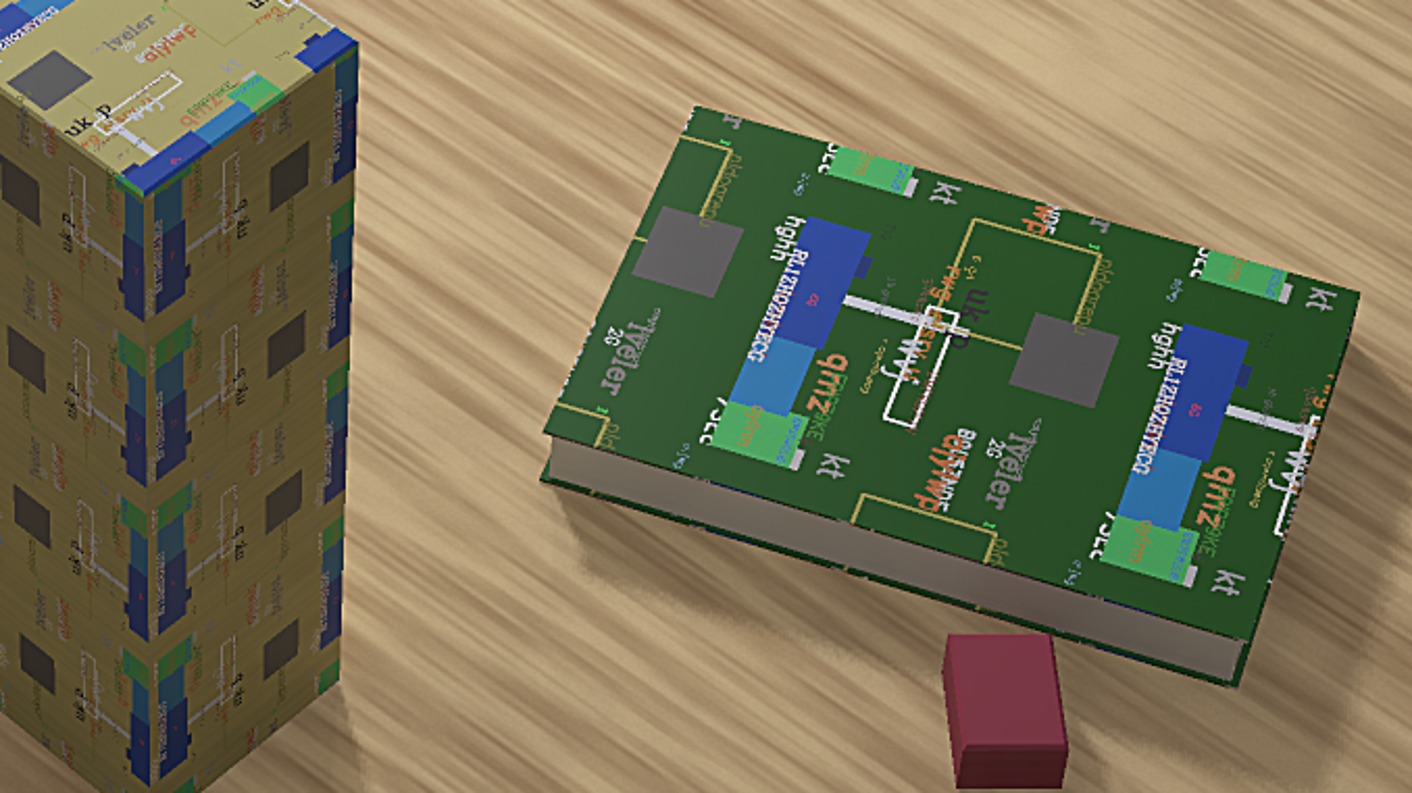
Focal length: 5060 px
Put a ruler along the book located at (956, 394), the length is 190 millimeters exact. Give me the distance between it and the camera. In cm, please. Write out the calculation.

True span = 19.0 cm (given)
Endpoints: (613, 285), (1301, 492)
Span in pixels = √((1301 − 613)² + (492 − 285)²) = 718 px
Distance from the camera = focal length × true span / span in pixels = 5060 × 19.0 / 718 = 133.9 cm
